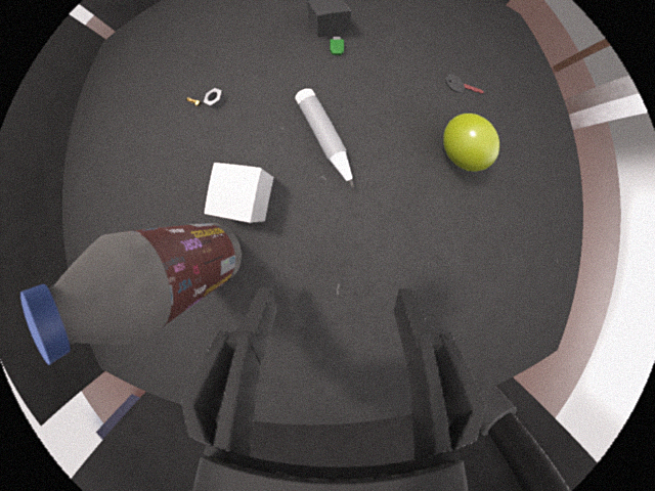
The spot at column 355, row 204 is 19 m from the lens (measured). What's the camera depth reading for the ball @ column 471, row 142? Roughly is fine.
about 14 cm
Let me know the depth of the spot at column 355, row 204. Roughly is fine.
About 19 cm, going by the photo. Is 19 m a typo?
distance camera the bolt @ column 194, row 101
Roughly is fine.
about 17 cm
